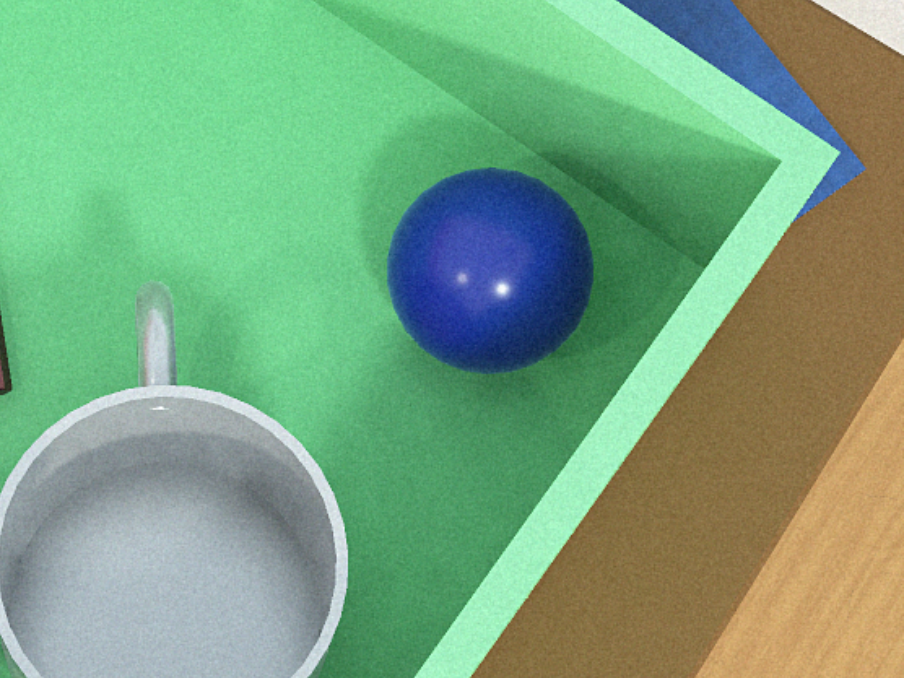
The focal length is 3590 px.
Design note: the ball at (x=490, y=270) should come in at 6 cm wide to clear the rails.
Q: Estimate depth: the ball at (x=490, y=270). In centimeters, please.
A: 96.1 centimetres
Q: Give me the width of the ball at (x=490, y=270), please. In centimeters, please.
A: 5.5 centimetres
